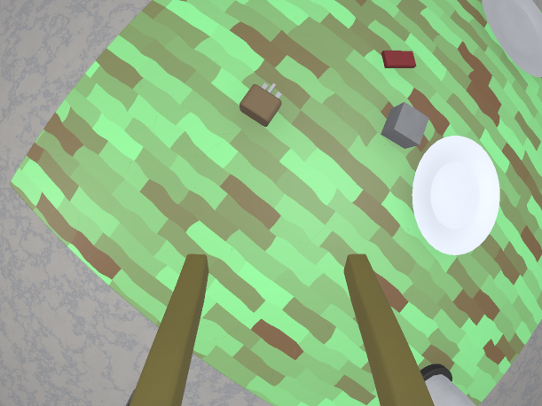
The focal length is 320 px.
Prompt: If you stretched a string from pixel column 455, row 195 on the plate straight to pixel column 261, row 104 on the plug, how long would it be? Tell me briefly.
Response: Straight line: 33.7 cm.

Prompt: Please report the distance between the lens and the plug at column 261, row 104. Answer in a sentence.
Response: Its depth is about 39.4 cm.

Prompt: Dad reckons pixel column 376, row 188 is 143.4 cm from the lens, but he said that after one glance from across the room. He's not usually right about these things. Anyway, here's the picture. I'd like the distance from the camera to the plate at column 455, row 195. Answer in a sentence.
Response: The camera is 46.7 cm from the plate at column 455, row 195.

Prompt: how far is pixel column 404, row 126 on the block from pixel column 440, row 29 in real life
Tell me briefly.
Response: Roughly 23.3 cm in a straight line.

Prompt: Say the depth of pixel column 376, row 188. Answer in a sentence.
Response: Its depth is about 45.7 cm.

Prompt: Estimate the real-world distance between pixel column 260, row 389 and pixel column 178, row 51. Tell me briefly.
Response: approx 52.7 cm

